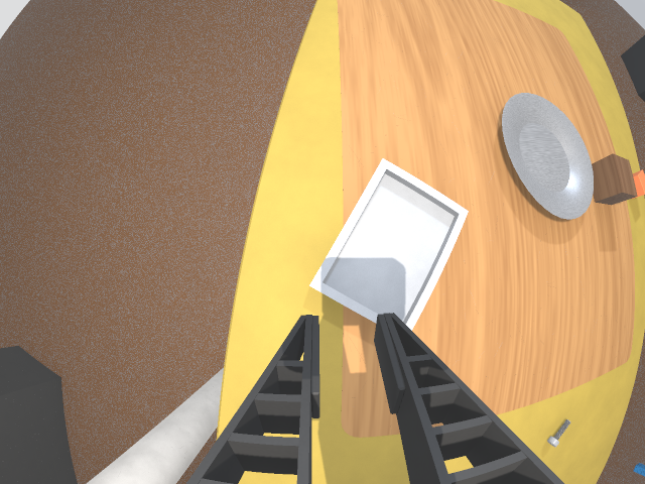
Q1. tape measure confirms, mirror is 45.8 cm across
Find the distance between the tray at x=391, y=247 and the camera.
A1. ~22 cm.

